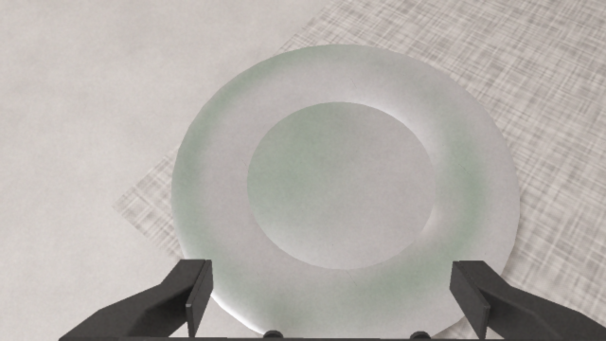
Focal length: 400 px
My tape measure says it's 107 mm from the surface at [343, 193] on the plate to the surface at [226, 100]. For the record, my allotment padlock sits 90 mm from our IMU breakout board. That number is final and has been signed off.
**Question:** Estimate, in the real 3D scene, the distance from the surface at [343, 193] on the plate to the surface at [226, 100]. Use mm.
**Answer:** 107 mm

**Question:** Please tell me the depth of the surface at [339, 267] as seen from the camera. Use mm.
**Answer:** 232 mm

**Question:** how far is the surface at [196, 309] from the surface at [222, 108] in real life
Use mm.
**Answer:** 180 mm

